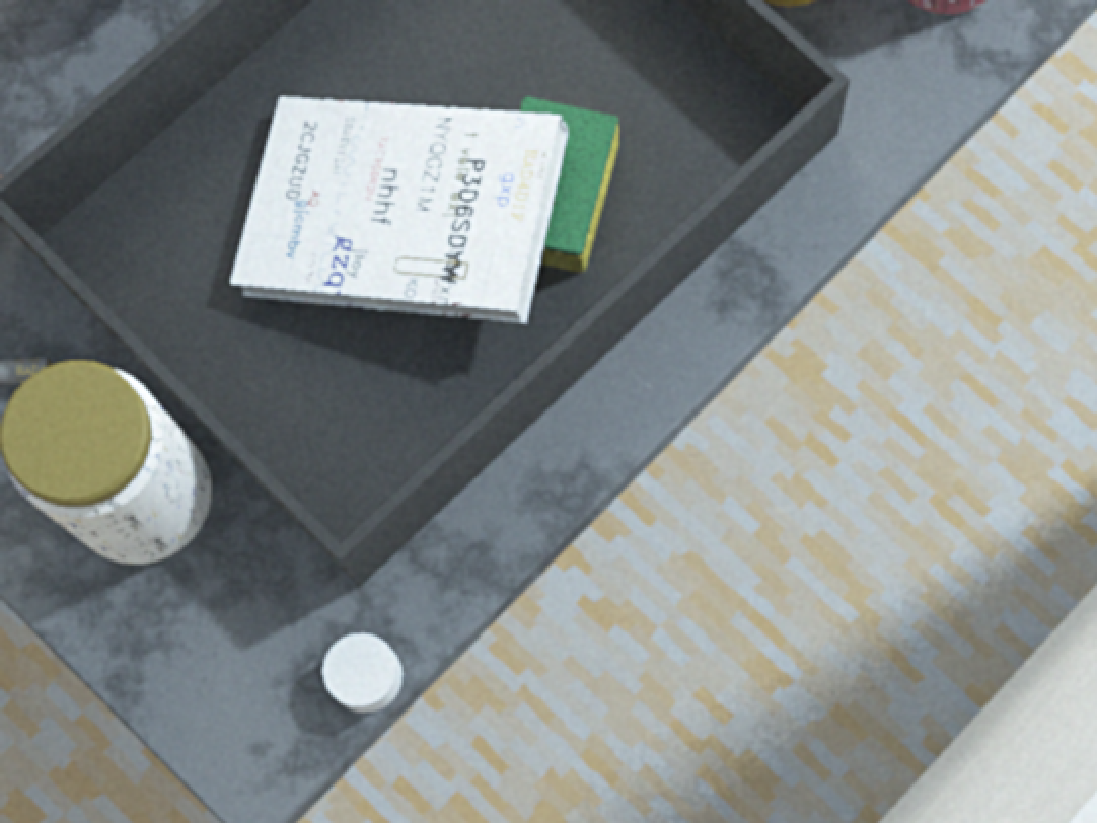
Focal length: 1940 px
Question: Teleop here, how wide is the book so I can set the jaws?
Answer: I'd estimate 0.126 m.

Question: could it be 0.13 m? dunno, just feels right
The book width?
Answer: The book: about 0.126 m.

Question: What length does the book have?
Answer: Roughly 0.18 m.

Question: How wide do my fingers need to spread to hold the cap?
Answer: Something like 0.044 m.

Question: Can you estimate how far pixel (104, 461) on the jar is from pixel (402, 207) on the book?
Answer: About 0.244 m.

